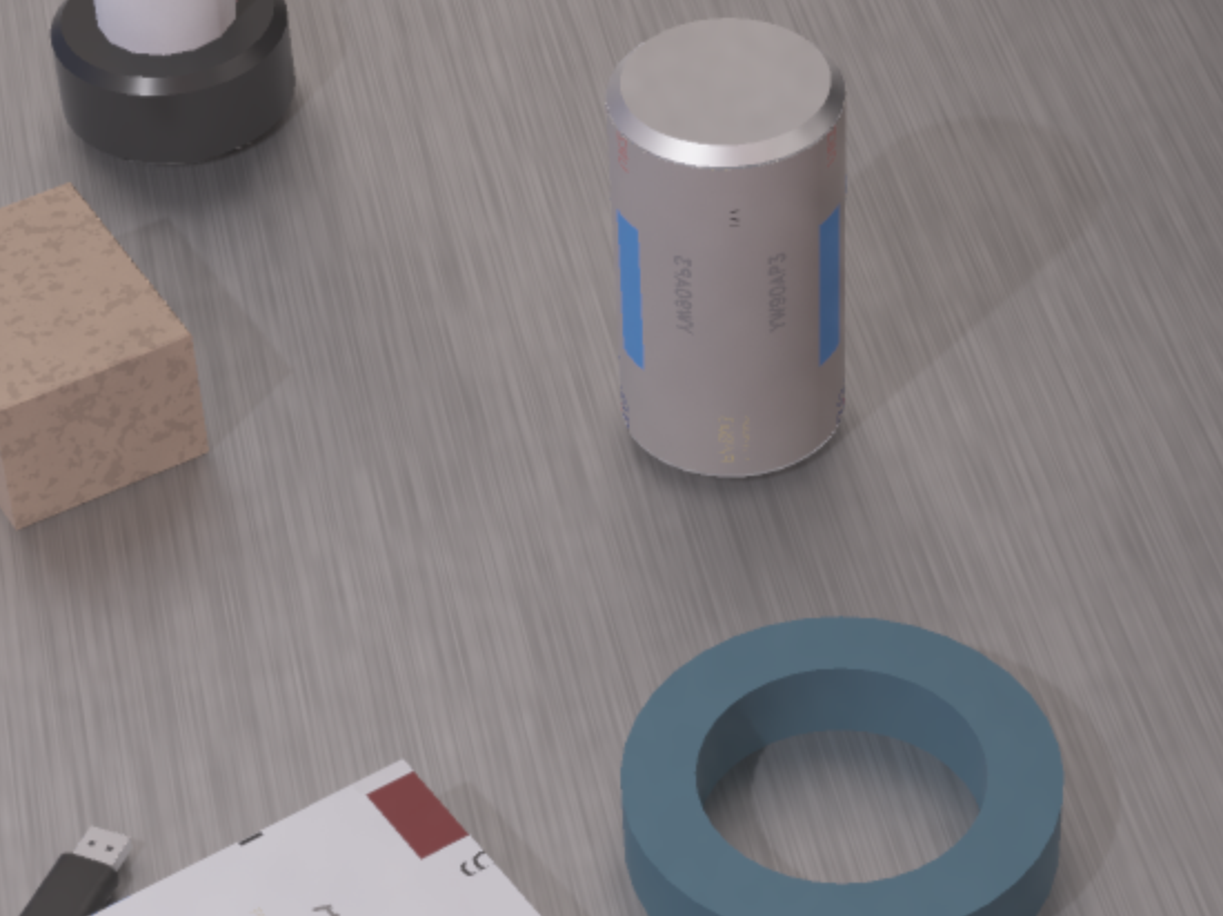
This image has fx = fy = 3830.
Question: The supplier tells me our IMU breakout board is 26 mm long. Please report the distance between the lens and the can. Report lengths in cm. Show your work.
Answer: True size ~ 13.3 cm
Opposite edges: (726, 18), (726, 476)
Size in the image = 476 - 18 = 458 px
Depth = focal length * true size / size in the image = 3830 * 13.3 / 458 = 111.2 cm
